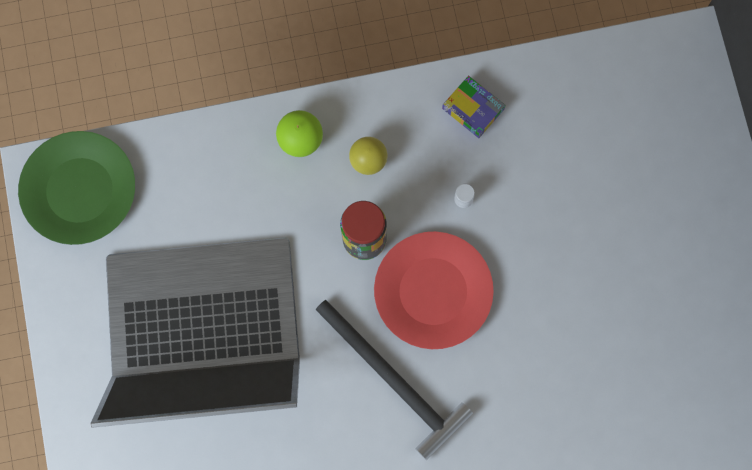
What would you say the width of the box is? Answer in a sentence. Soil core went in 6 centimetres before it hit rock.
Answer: My estimate is 9 centimetres.
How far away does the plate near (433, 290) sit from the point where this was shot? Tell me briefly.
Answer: Maybe 213 centimetres.
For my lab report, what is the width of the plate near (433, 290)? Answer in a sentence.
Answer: That'd be about 20 centimetres.
